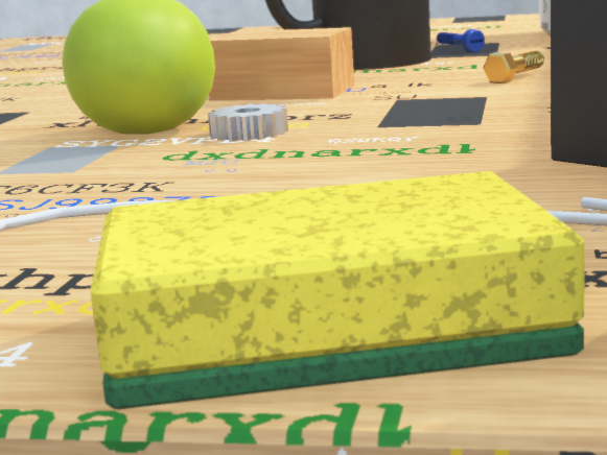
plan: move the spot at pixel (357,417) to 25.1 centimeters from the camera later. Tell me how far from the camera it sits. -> 19.6 centimeters
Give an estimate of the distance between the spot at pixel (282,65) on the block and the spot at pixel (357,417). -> 39.2 centimeters
